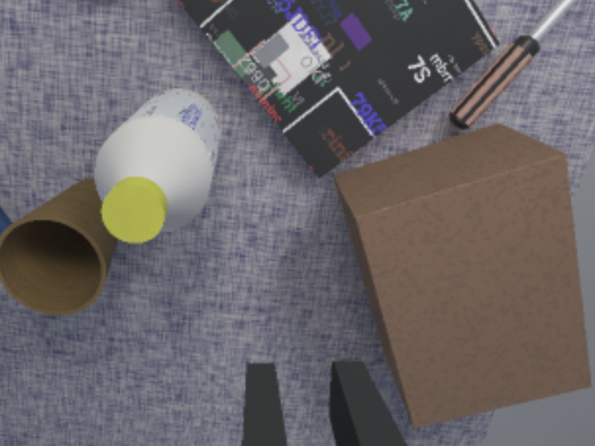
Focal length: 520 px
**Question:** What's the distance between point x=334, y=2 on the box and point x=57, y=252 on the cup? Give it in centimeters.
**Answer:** 27.4 centimetres

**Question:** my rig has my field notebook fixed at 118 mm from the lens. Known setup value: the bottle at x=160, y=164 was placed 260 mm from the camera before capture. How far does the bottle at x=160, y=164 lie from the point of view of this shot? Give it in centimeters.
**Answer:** 26 centimetres

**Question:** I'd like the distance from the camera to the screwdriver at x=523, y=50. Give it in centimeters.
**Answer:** 38.9 centimetres

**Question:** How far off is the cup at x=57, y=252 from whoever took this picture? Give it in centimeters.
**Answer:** 38.2 centimetres

